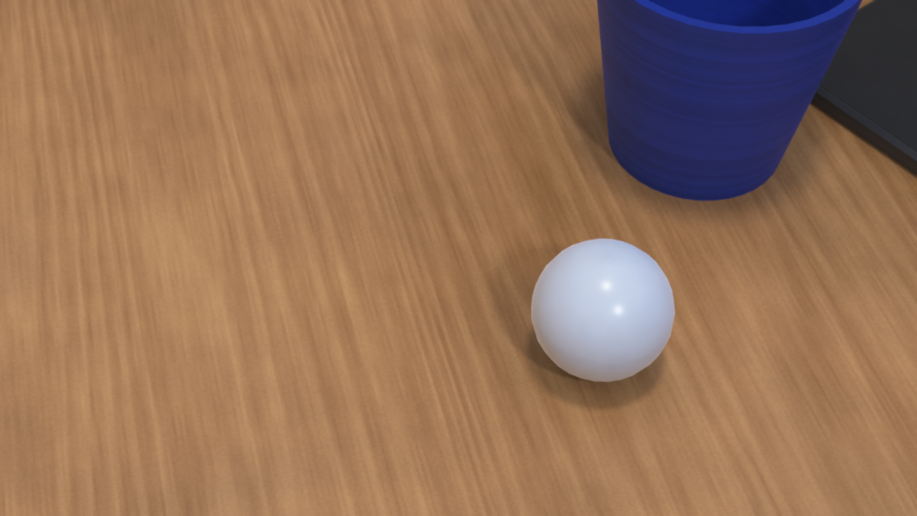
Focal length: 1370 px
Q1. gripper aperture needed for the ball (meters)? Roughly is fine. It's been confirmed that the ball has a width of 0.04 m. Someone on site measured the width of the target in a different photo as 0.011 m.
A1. 0.04 m

